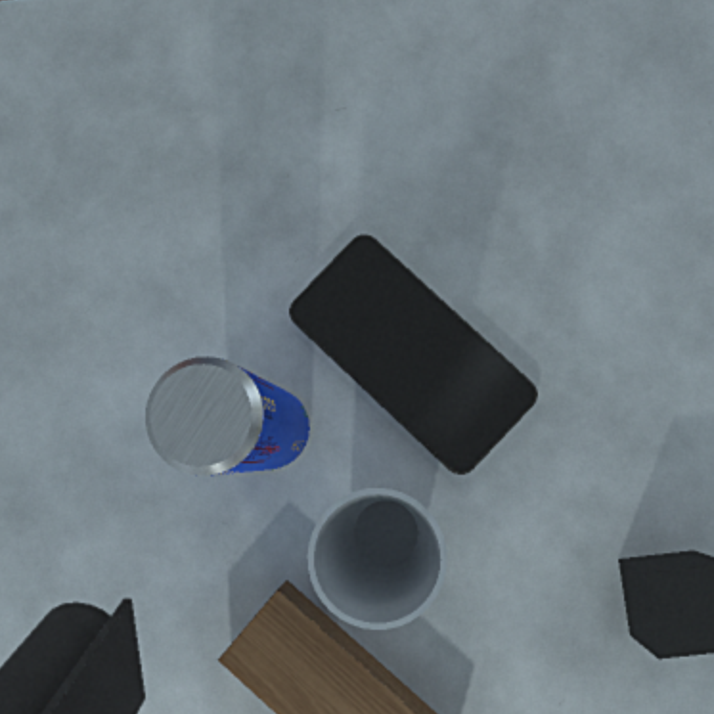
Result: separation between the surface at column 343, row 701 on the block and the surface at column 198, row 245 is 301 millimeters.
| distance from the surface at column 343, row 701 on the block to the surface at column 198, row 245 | 301 millimeters |
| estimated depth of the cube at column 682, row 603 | 324 millimeters |
